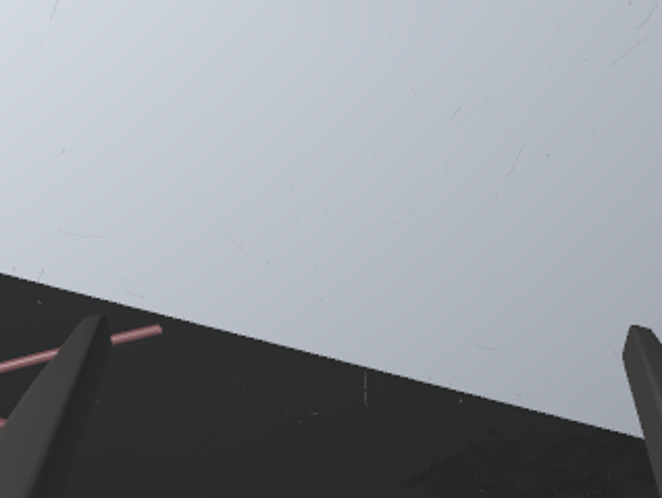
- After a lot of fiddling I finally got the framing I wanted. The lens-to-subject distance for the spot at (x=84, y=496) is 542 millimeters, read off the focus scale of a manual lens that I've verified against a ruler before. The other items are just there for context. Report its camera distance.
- 542 millimeters
